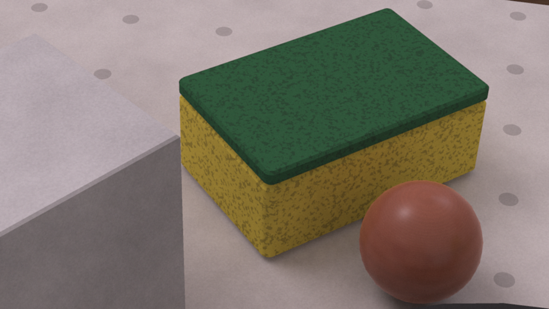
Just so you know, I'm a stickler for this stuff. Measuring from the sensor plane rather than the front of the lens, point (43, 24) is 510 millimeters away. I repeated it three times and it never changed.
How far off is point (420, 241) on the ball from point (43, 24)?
I get 223 millimeters.

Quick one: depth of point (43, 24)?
510 millimeters from the camera.

